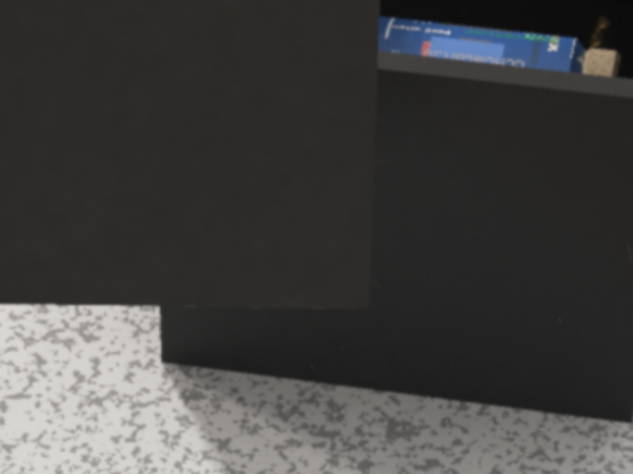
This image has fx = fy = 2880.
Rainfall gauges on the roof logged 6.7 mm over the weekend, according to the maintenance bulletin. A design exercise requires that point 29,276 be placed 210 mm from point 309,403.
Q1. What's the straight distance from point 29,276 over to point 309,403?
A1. 178 mm

